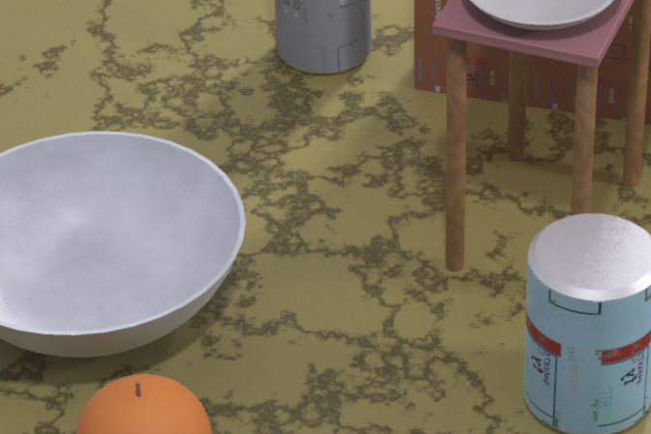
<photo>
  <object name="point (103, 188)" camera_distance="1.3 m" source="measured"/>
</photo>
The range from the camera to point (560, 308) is 1.12 m.
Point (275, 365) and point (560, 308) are 0.17 m apart.
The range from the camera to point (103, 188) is 1.3 m.
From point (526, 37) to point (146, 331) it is 0.24 m.
